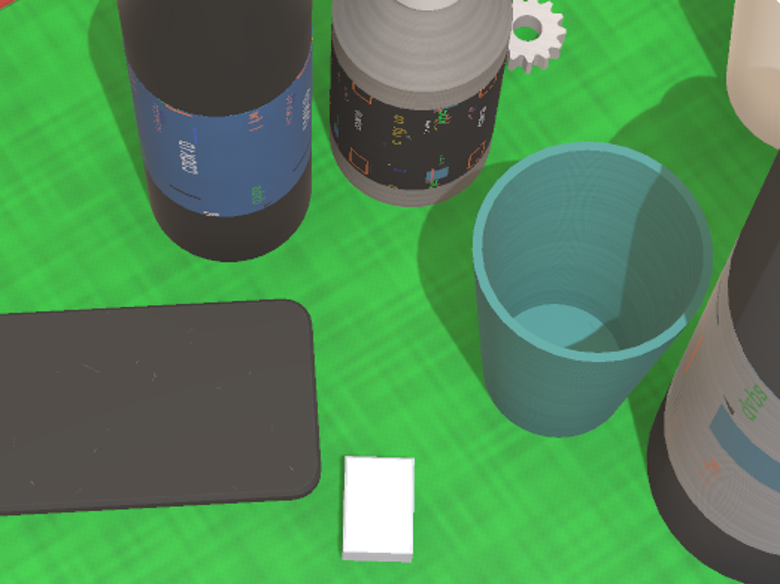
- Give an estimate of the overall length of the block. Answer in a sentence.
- I make the block about 3.5 cm.
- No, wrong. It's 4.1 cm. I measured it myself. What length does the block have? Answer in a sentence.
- It's 4.1 cm, as stated.
